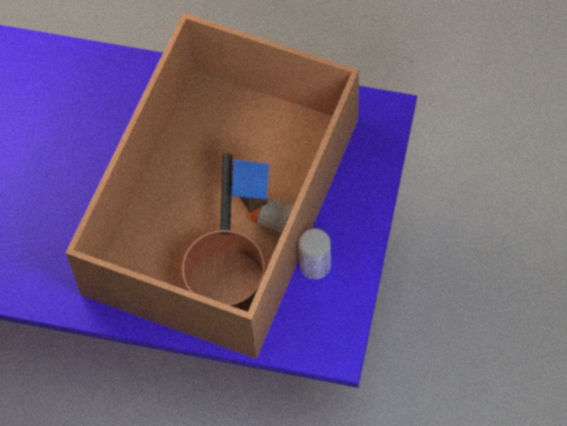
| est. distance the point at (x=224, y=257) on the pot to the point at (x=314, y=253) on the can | 0.2 m. |
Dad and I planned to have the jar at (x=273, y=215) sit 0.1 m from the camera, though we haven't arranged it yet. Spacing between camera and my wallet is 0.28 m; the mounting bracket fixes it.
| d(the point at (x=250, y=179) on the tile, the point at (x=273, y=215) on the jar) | 0.1 m. |
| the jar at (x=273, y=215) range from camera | 3.5 m. |
